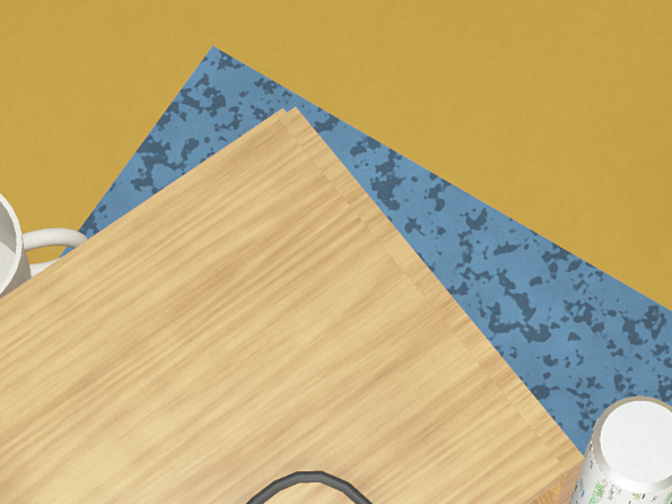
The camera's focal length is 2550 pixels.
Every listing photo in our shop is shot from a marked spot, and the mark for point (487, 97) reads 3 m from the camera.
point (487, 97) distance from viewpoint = 3 m
